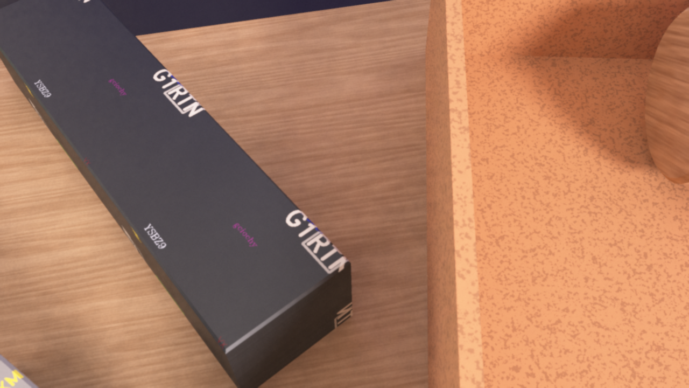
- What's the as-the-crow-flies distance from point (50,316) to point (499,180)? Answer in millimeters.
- about 170 millimeters
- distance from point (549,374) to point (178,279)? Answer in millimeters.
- about 118 millimeters
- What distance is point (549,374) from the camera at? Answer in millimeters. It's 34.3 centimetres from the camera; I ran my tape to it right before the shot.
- 343 millimeters
